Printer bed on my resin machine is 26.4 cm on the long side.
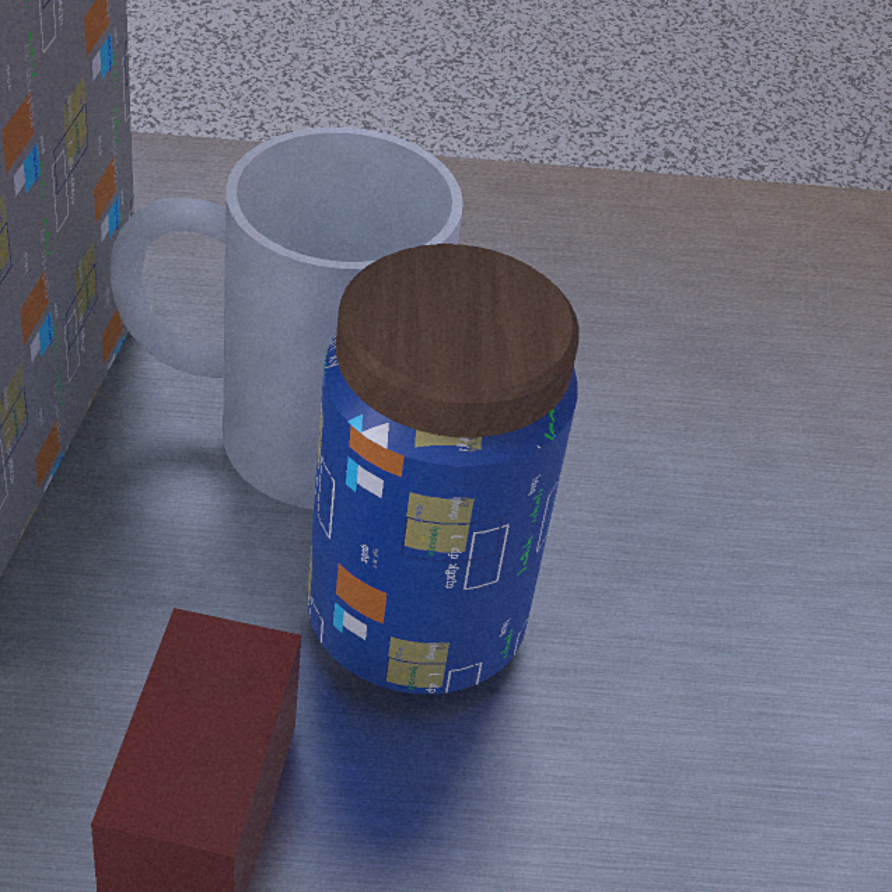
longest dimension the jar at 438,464 12.3 cm
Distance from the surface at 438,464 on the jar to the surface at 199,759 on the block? 9 cm
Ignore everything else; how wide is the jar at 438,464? 6.1 cm
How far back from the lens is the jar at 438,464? 37.6 cm
